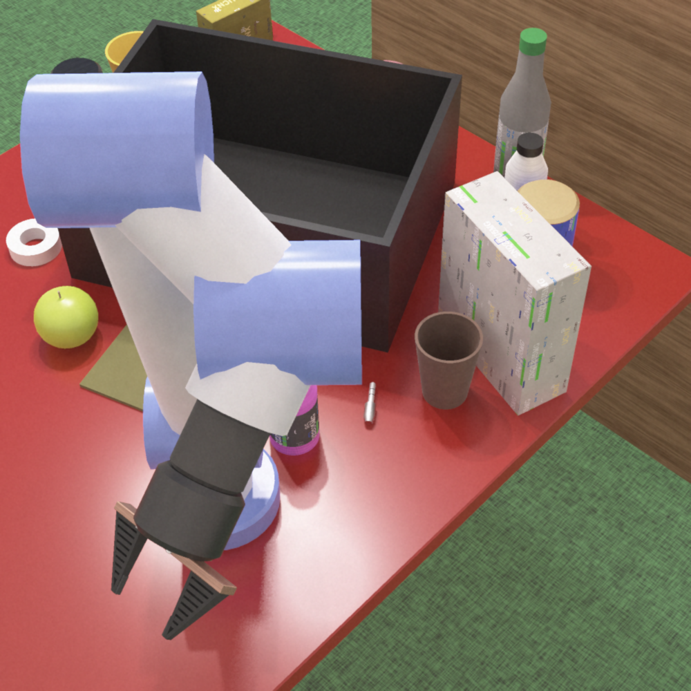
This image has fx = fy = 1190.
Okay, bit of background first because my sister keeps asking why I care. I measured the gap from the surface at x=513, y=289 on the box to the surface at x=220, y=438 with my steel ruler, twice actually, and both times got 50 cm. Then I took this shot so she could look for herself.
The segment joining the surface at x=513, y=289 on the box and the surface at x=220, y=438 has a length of 50 cm.
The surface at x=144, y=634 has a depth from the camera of 110.5 cm.
